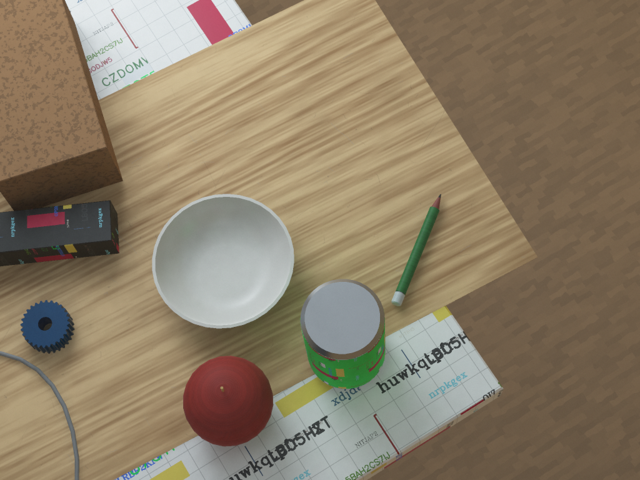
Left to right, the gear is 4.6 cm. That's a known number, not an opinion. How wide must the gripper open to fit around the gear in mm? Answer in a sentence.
The true width of the gear is 46 millimetres.
